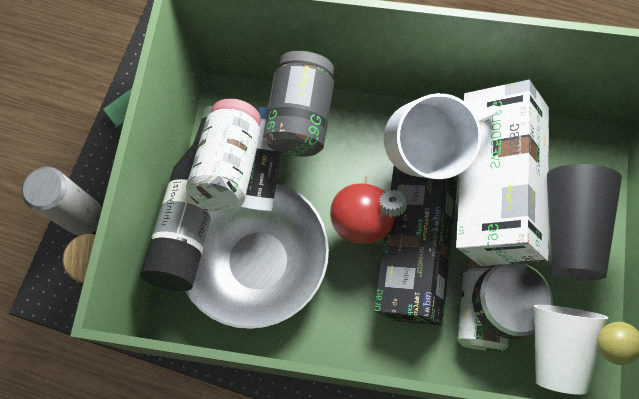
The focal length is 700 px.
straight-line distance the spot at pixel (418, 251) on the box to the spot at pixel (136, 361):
899 millimetres
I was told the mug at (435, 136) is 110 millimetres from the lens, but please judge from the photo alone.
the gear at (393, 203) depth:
776 millimetres
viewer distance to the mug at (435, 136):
822 millimetres
